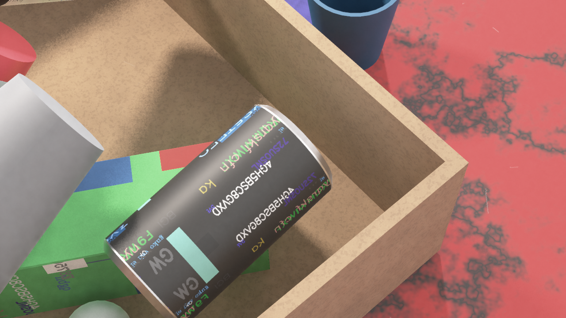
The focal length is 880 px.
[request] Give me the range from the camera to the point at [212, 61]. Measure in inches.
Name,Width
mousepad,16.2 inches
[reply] 26.6 inches
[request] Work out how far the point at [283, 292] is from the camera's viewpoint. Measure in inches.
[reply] 22.9 inches
